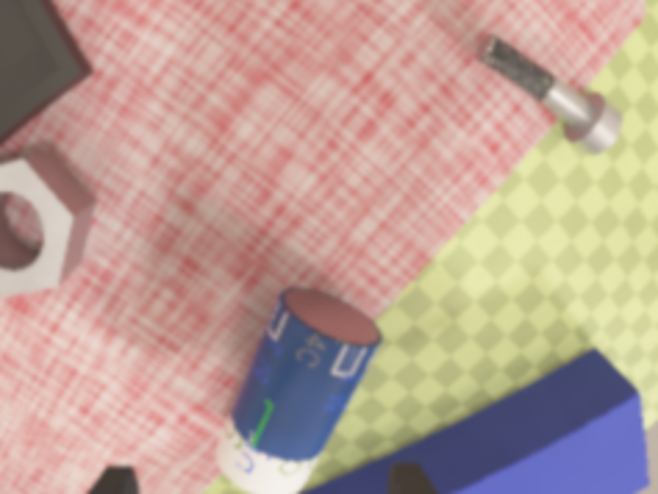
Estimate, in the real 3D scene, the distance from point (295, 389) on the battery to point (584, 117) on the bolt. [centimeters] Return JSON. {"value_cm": 11.7}
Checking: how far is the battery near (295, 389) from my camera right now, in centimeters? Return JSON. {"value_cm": 13.6}
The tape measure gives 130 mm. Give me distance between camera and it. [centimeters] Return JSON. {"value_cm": 13}
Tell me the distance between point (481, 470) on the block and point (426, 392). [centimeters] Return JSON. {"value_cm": 3.4}
